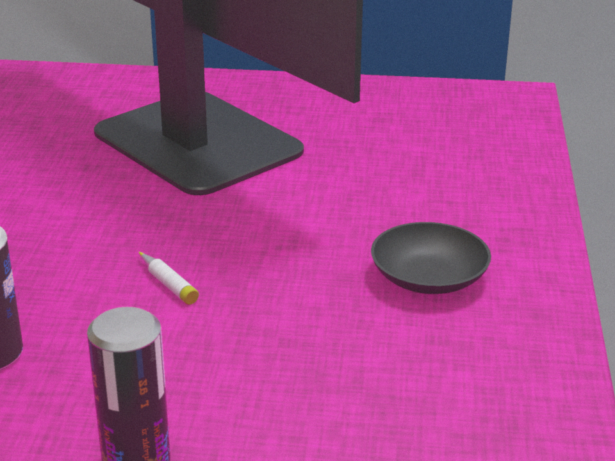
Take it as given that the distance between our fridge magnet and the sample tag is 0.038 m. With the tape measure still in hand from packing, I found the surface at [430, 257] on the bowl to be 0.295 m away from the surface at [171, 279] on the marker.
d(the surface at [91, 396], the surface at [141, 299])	0.165 m
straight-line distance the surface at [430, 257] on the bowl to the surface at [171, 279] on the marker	0.295 m
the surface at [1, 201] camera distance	1.451 m
